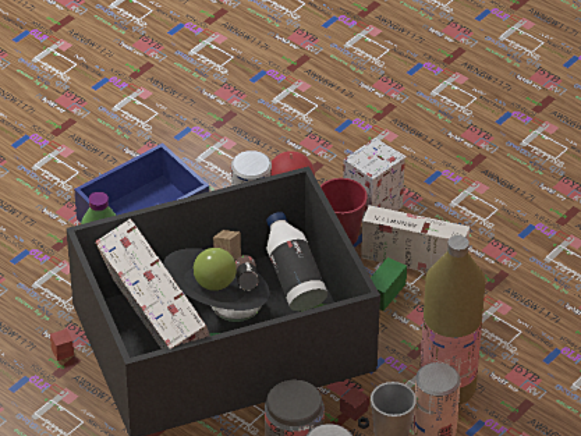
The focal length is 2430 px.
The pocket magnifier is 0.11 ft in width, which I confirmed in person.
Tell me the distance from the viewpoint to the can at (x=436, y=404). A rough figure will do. about 12 ft
